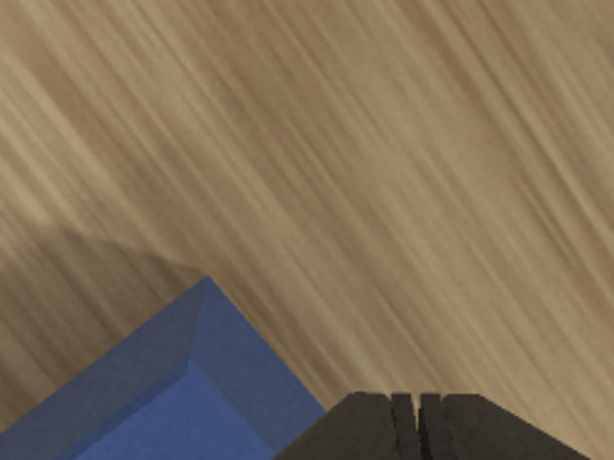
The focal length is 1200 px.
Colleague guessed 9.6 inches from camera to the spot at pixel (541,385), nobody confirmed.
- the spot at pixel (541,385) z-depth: 8.4 inches.
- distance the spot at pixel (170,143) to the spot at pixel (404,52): 1.6 inches.
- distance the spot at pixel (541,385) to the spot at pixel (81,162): 3.5 inches.
